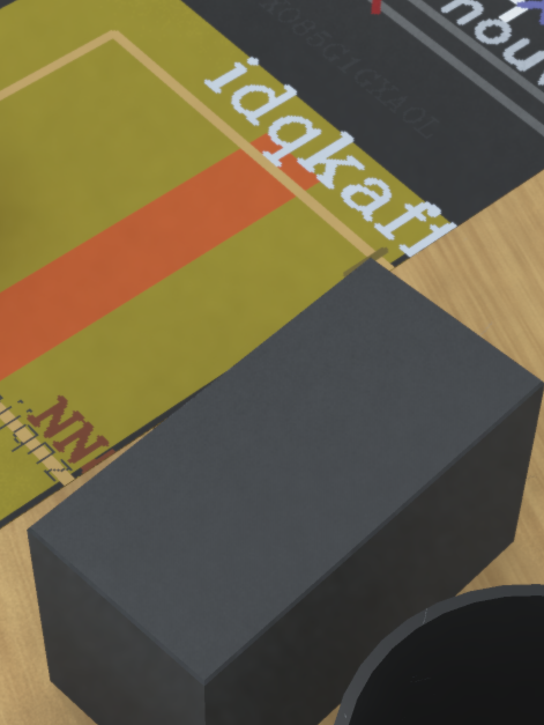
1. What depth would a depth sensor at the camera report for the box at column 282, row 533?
0.491 m
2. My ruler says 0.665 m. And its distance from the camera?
0.665 m
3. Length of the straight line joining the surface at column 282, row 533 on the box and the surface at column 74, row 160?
0.308 m
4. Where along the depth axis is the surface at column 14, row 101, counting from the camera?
0.94 m
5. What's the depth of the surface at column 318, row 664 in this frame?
0.699 m
